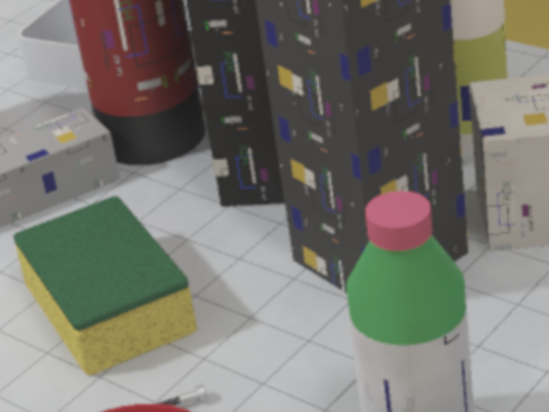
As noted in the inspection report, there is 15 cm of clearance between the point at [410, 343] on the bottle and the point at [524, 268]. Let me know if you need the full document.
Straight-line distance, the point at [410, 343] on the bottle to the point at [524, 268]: 15 cm.
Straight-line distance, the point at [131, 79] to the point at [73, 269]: 13 cm.
